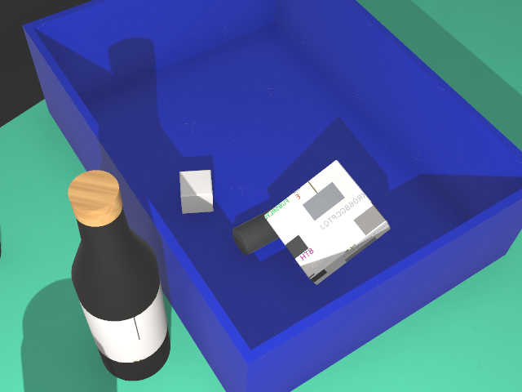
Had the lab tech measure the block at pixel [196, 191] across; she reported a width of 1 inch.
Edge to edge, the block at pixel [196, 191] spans 1 inch.
